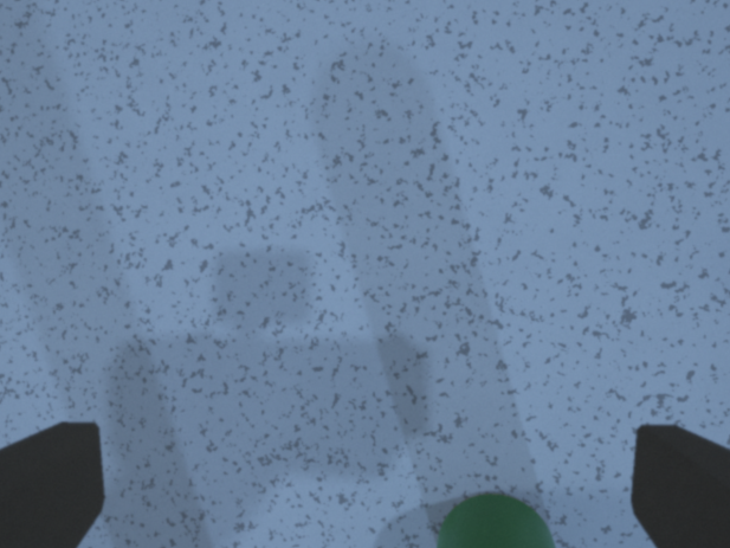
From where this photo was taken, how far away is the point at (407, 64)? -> ~344 millimetres.
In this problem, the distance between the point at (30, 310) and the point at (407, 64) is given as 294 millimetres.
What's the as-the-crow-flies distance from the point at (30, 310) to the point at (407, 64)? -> 294 millimetres.
